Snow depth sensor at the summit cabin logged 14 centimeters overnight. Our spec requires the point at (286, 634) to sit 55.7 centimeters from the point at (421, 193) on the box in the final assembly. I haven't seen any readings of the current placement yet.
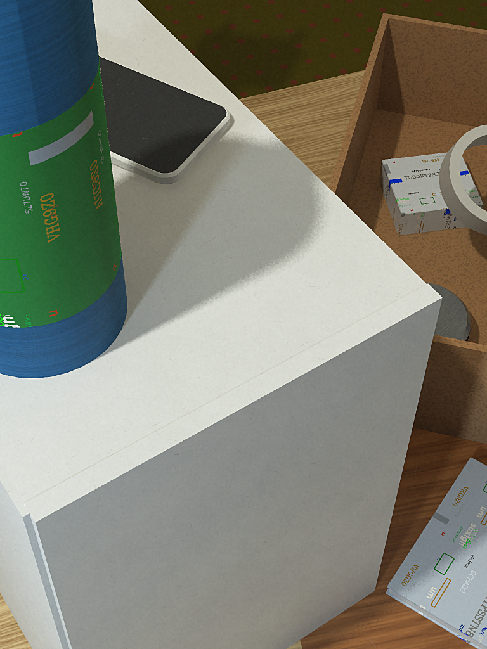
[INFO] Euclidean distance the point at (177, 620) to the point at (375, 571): 20.6 centimeters
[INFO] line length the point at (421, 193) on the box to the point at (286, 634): 46.5 centimeters
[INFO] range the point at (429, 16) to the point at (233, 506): 192.2 centimeters
